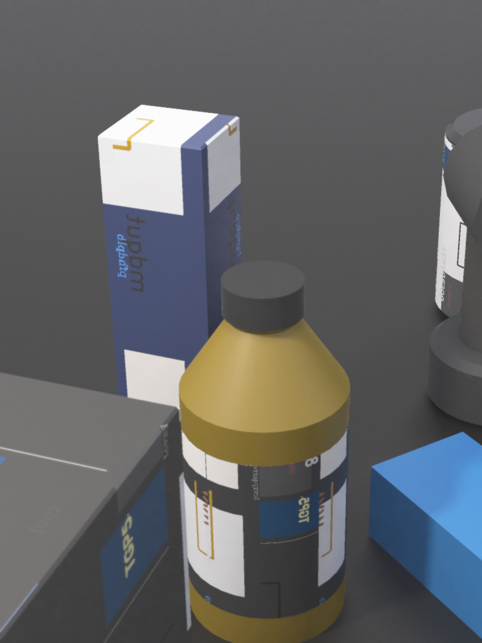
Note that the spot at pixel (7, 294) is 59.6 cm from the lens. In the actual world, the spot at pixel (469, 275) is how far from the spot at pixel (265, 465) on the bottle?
15.8 cm
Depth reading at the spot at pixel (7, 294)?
59.6 cm
